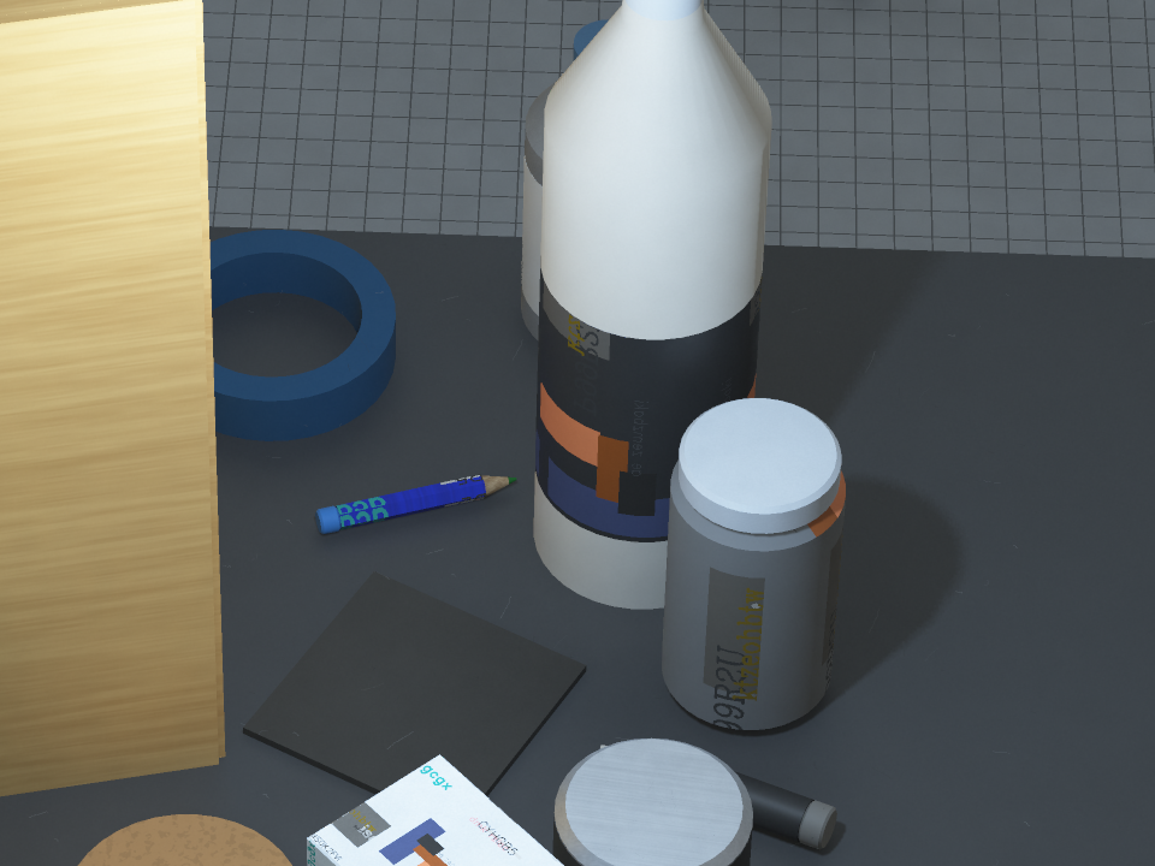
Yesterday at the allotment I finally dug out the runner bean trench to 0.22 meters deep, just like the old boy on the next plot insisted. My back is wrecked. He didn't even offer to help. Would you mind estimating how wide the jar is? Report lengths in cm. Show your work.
Depth ≈ 225.5 cm
Edge pixels: (666, 559), (839, 568)
Size in the image = √((839 − 666)² + (568 − 559)²) = 173 px
Focal length ≈ 5740 px
Actual size = depth × size in the image ÷ focal length = 225.5 × 173 ÷ 5740 = 6.8 cm
